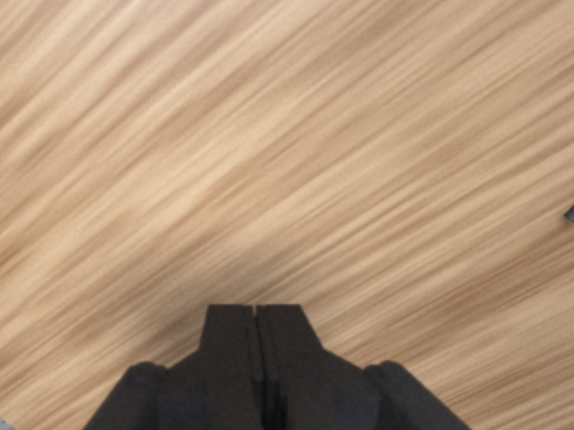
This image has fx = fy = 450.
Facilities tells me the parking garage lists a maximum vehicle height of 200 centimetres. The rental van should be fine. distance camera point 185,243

17 centimetres.

